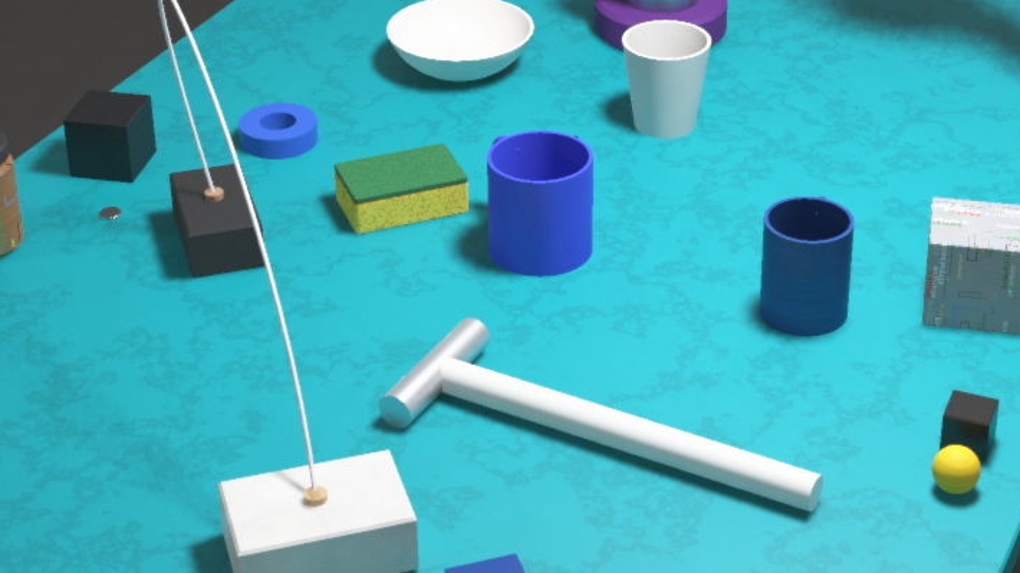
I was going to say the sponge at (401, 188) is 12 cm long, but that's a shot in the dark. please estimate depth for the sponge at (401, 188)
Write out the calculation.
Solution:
True size ≈ 10.5 cm
Opposite edges: (338, 200), (465, 176)
Size in pixels = √((465 − 338)² + (200 − 176)²) = 129 px
Focal length ≈ 2150 px
Depth = focal length × true size ÷ size in pixels = 2150 × 10.5 ÷ 129 = 175.0 cm
